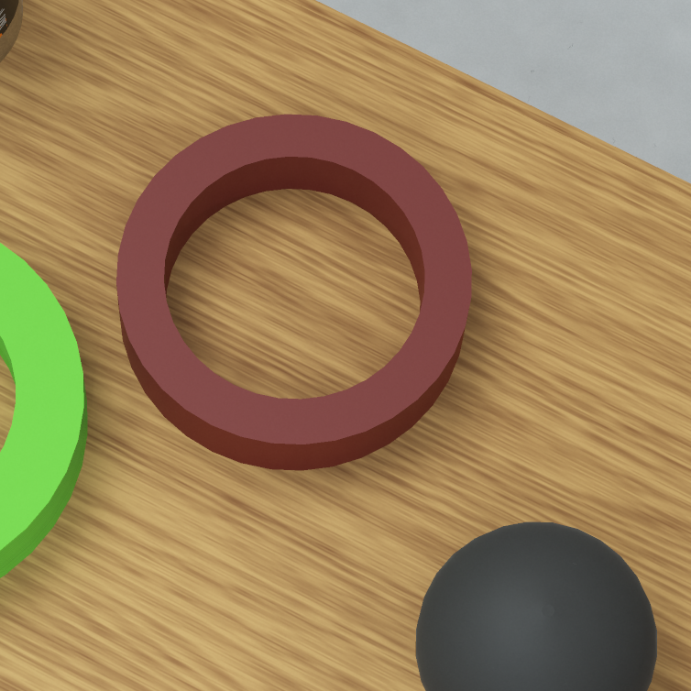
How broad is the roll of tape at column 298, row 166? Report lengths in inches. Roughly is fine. 4 in
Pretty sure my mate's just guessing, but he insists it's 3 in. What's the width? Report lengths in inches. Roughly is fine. 4 in
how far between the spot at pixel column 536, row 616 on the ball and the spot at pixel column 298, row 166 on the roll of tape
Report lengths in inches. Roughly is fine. 7 in
